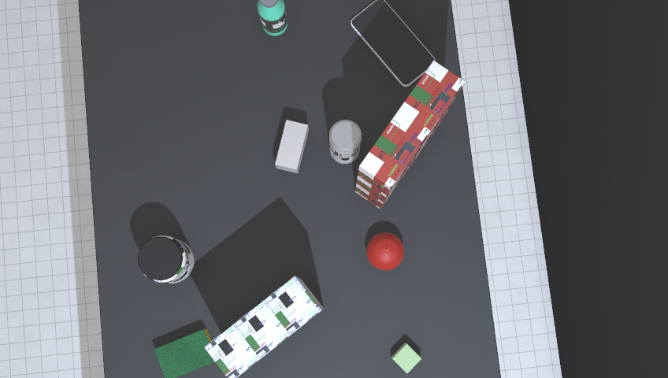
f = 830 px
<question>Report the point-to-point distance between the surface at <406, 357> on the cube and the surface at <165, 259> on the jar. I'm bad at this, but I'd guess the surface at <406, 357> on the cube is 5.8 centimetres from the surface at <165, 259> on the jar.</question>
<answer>43.4 centimetres</answer>
